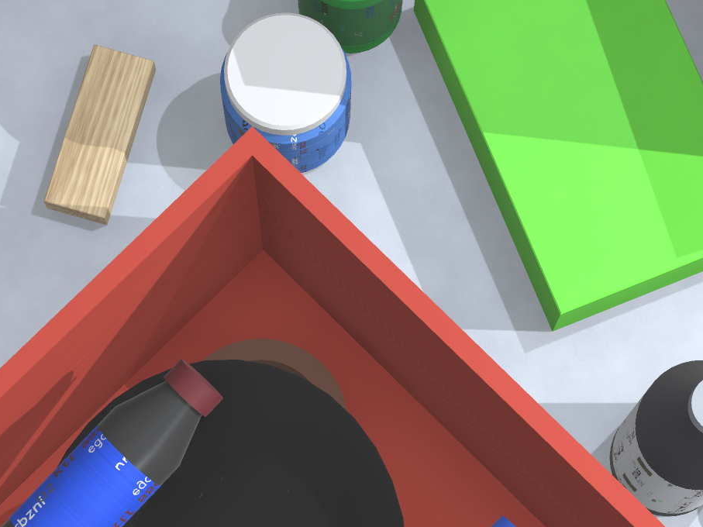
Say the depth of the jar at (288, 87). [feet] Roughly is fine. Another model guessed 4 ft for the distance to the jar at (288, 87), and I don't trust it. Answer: 5 ft
